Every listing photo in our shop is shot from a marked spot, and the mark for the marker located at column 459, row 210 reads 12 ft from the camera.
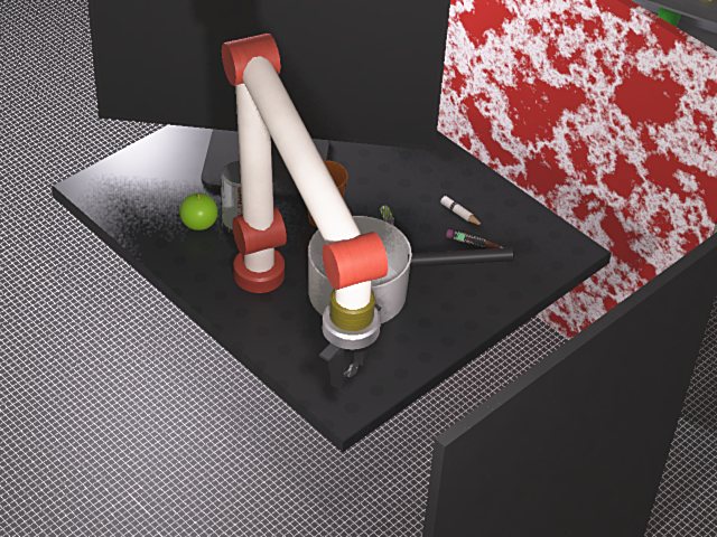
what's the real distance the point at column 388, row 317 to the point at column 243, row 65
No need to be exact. Approx. 2 ft.
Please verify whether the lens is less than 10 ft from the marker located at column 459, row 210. Nope.
